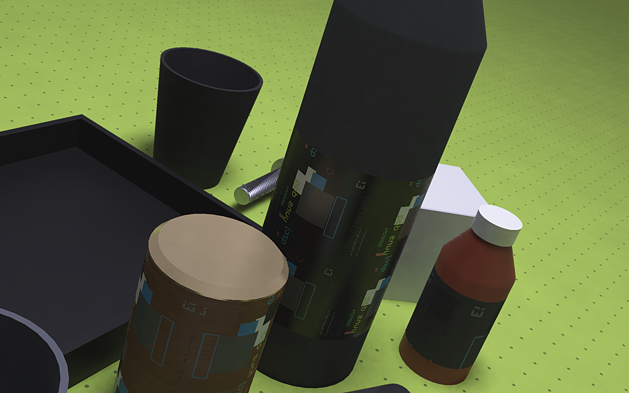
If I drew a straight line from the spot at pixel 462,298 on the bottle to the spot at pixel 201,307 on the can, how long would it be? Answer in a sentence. They're about 203mm apart.
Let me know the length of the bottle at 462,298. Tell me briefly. Looks like 129mm.
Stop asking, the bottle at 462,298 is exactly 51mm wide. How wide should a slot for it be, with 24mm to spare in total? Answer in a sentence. That comes to 75mm.
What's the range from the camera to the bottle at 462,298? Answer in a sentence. The camera is 510mm from the bottle at 462,298.
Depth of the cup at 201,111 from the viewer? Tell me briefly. Depth: 627mm.
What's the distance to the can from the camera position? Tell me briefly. 375mm.
